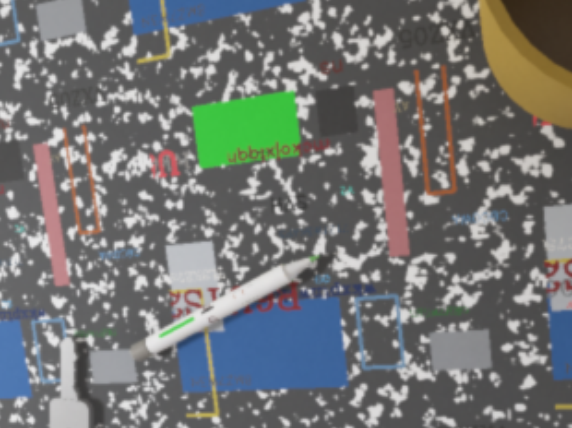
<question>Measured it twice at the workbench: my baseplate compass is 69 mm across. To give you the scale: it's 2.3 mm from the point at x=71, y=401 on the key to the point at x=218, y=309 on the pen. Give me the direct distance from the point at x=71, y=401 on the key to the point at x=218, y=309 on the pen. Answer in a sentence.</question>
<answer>I think there's been a mix-up: it looks like 91 mm, not 2.3 mm.</answer>
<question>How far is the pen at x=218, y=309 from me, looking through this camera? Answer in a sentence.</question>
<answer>The camera is 291 mm from the pen at x=218, y=309.</answer>
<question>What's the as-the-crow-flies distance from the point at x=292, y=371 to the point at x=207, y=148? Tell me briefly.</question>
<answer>approx 101 mm</answer>
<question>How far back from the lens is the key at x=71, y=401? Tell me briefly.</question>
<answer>320 mm.</answer>
